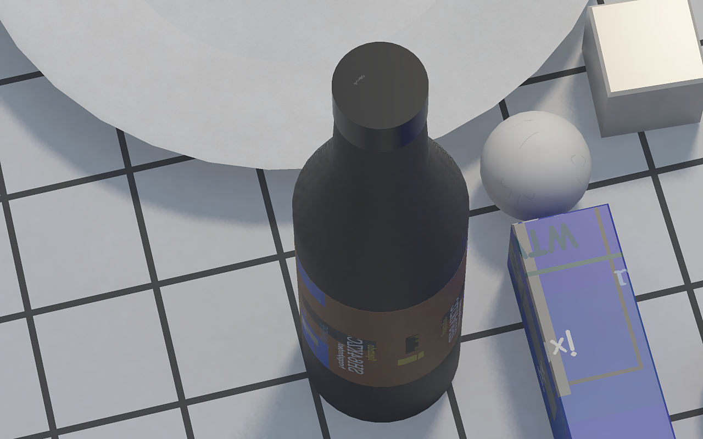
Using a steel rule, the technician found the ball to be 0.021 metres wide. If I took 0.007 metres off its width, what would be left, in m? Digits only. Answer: 0.014
